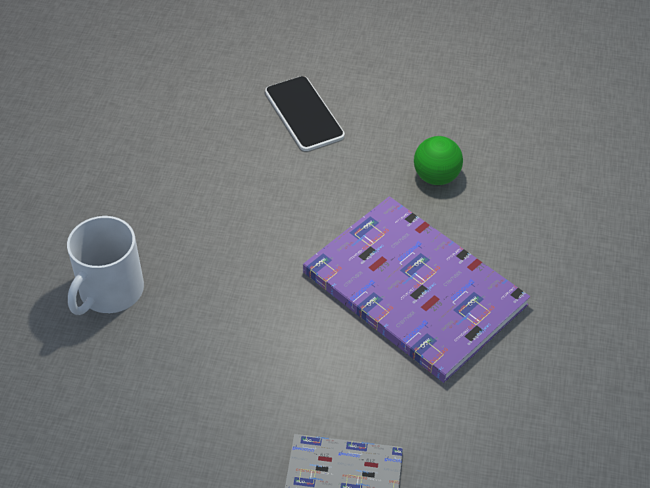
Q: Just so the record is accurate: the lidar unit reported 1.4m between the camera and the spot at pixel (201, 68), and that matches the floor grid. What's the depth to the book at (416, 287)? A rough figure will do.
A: 1.2m
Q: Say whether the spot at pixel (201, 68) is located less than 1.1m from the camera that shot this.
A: nope
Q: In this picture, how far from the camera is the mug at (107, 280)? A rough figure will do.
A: 1.1m
